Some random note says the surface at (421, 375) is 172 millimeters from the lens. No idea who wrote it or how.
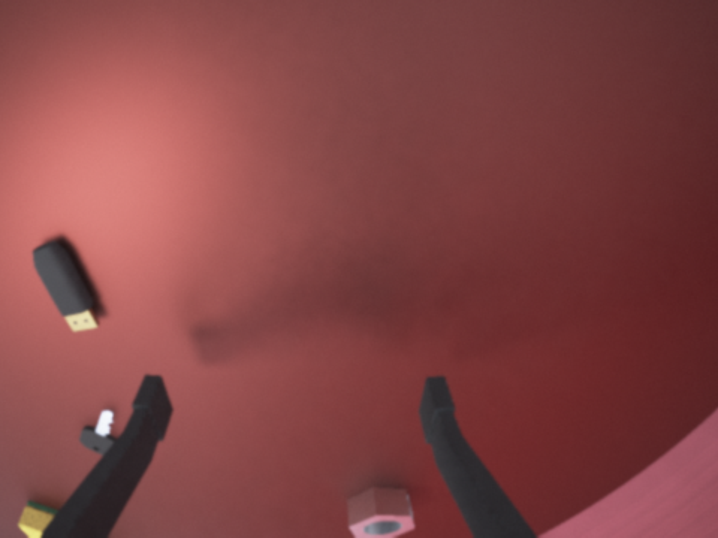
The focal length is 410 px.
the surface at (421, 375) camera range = 179 millimeters
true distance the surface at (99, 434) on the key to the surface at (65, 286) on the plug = 107 millimeters
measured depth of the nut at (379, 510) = 215 millimeters
